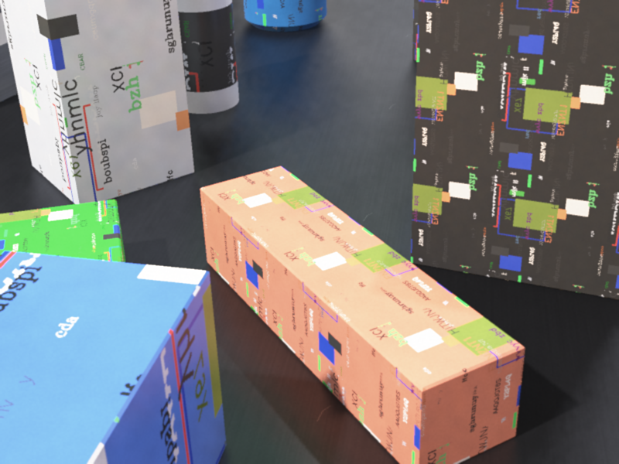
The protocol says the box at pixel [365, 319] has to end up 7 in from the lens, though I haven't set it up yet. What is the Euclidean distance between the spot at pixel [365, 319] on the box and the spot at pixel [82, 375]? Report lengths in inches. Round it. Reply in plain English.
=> The direct distance between the spot at pixel [365, 319] on the box and the spot at pixel [82, 375] works out to 4 in.
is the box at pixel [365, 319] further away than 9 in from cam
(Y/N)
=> Y
